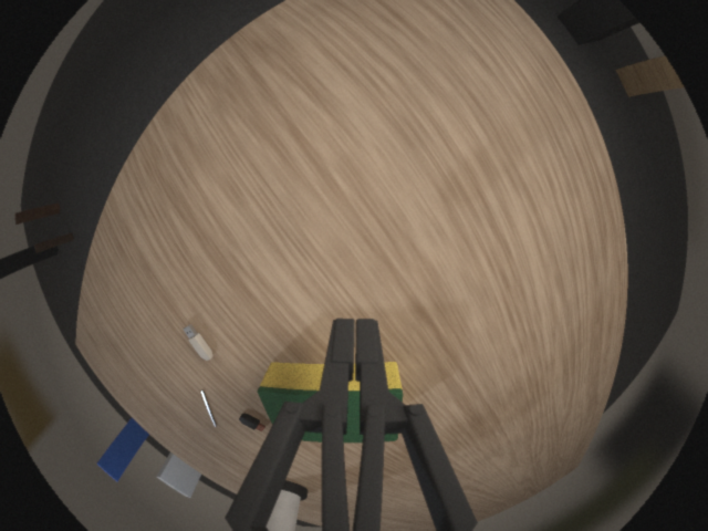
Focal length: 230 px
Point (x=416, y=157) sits 14.2 cm from the camera.
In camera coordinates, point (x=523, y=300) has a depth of 17.1 cm.
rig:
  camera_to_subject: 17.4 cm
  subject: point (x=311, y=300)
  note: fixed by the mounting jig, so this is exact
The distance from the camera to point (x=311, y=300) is 17.4 cm.
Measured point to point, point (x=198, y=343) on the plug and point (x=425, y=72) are 30 cm apart.
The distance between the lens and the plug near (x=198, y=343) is 18.2 cm.
